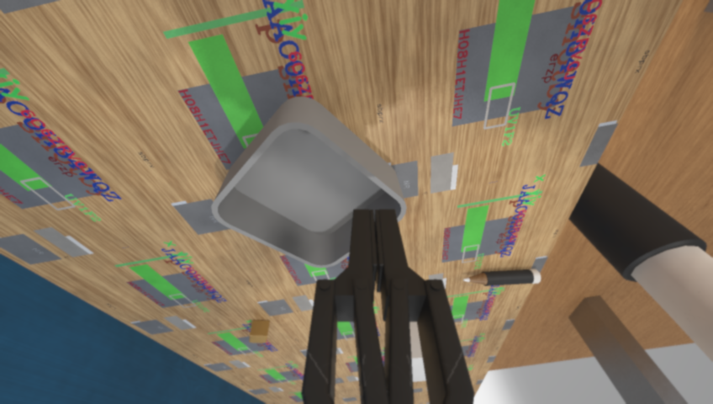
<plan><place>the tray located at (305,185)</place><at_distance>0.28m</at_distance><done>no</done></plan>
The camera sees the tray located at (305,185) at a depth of 0.237m.
